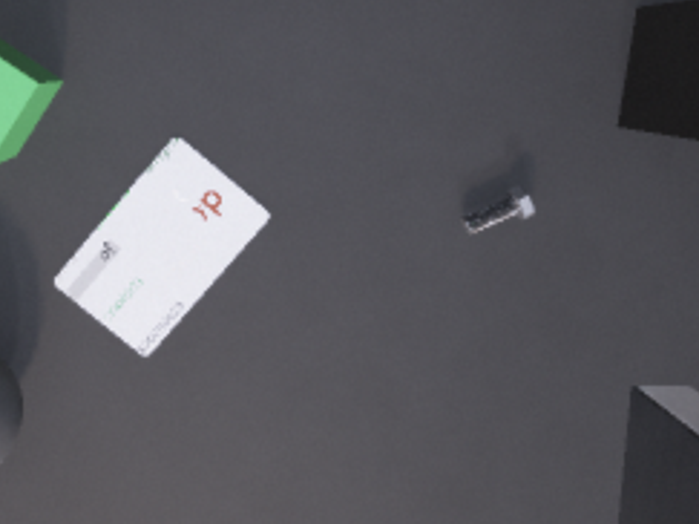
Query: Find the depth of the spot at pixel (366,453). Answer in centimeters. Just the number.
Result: 34
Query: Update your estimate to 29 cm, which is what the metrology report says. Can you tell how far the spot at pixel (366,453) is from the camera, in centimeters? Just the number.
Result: 29
